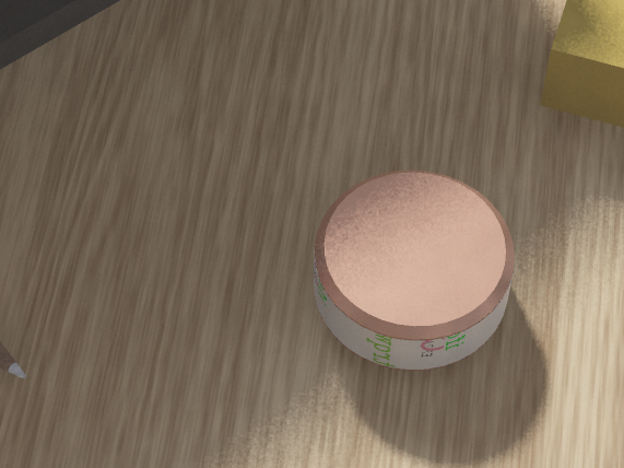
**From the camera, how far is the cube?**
Approximately 0.81 metres

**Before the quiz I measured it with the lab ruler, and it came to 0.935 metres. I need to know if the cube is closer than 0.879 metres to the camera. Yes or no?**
No

